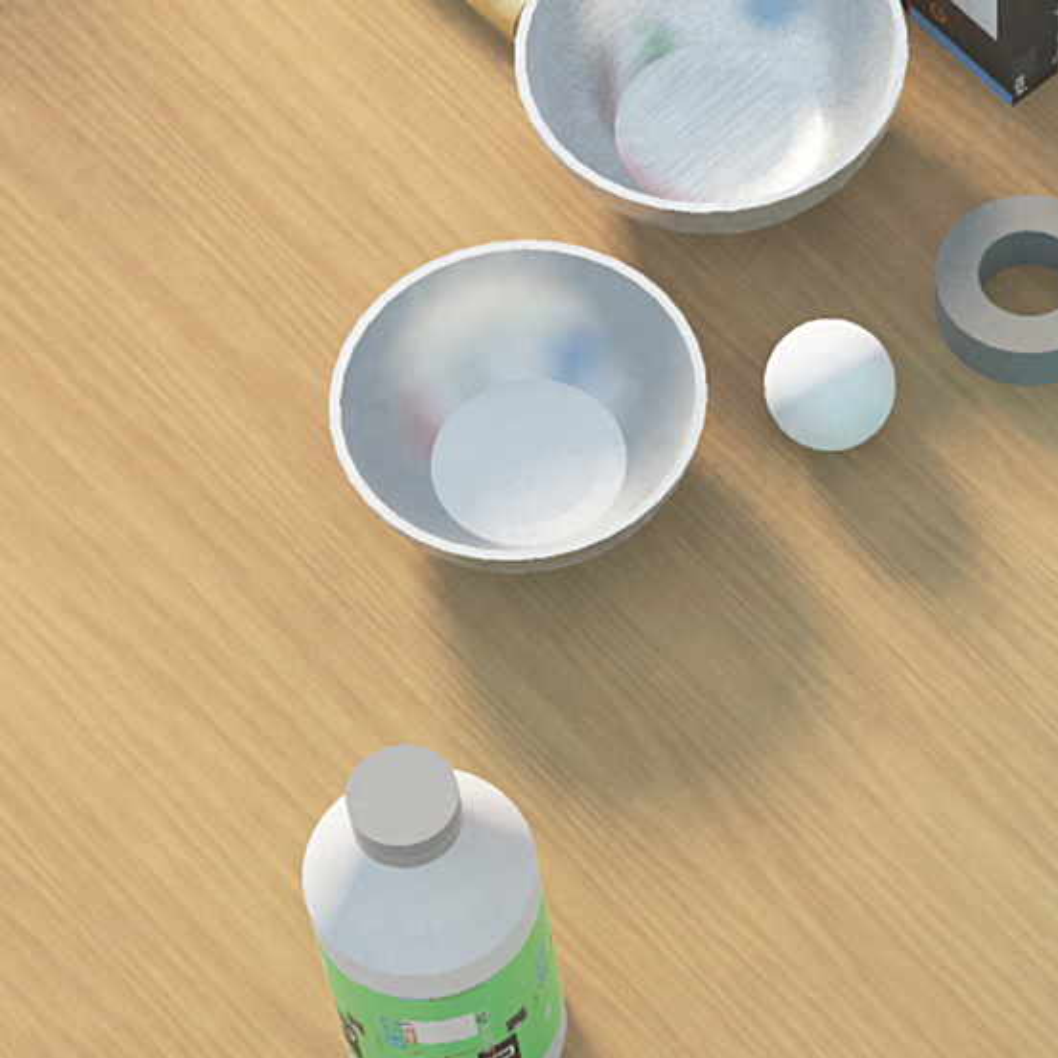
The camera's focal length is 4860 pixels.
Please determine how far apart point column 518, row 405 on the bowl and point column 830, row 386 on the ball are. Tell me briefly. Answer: roughly 0.1 metres
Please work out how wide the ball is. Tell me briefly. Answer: The ball: about 0.04 metres.
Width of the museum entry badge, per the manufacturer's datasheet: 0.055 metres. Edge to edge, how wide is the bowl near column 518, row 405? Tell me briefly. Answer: Close to 0.11 metres.
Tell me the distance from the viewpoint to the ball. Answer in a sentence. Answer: I'd say 1.46 metres.
